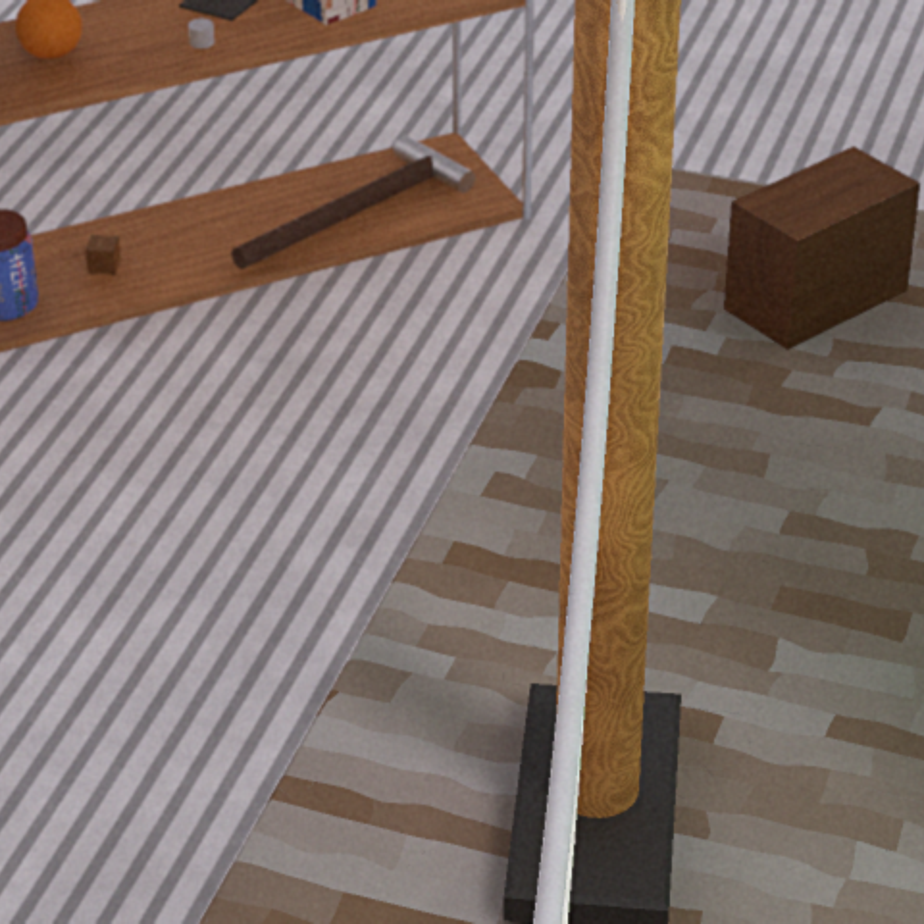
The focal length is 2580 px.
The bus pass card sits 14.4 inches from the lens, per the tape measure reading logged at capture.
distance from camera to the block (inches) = 42.2
